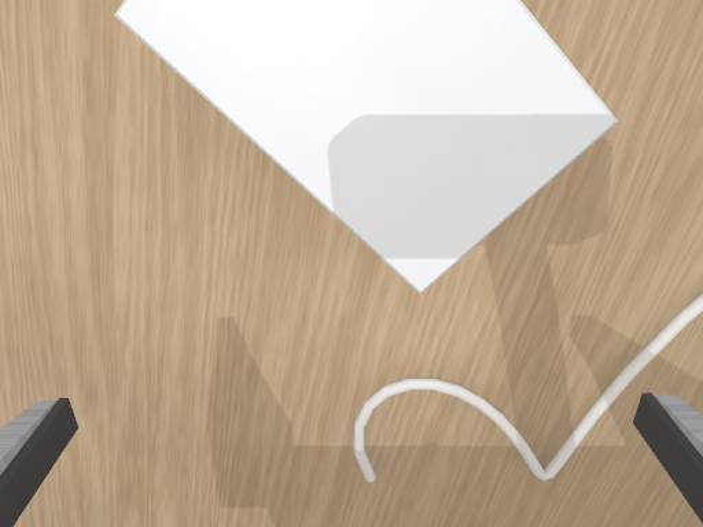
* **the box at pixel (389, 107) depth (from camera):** 107 mm
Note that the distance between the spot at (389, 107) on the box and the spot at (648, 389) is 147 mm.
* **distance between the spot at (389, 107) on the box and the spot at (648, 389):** 147 mm
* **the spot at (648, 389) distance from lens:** 176 mm
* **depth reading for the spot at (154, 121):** 142 mm
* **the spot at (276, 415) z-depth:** 184 mm
